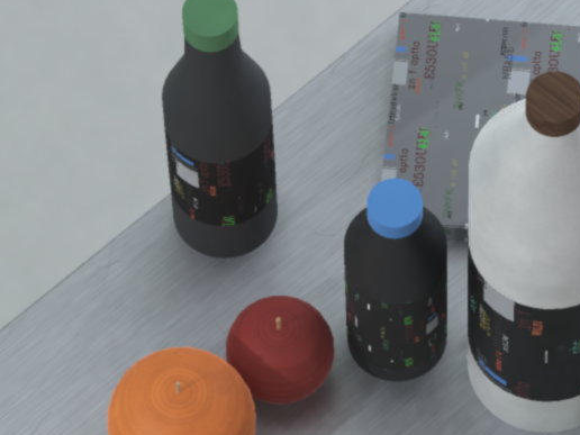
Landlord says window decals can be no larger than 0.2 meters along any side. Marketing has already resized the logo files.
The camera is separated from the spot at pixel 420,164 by 3.1 meters.
